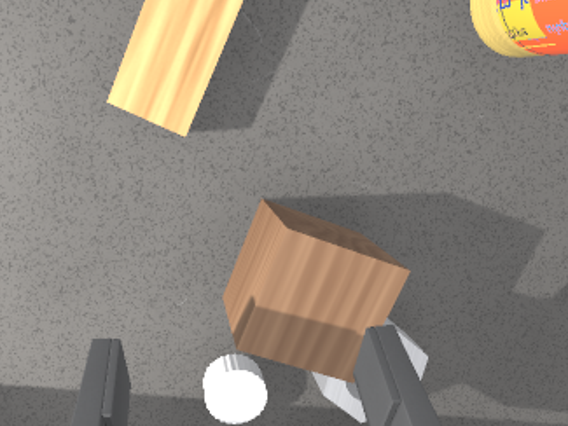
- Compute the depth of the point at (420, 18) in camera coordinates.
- ~19.3 cm
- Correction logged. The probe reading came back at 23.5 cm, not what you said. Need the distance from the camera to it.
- 23.5 cm
